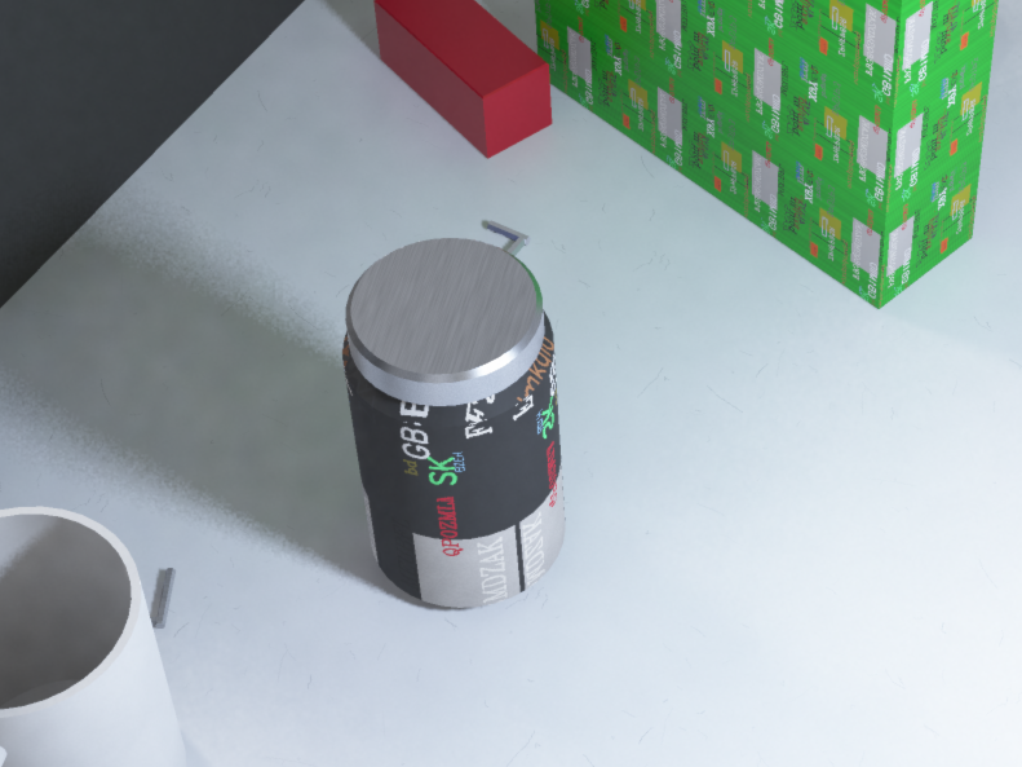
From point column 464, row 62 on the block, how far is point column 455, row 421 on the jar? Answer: Around 26 cm, point to point.
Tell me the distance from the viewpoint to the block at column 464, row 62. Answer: The camera is 103.9 cm from the block at column 464, row 62.
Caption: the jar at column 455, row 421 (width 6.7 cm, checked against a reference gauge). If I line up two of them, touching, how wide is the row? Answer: It works out to 13.4 cm.
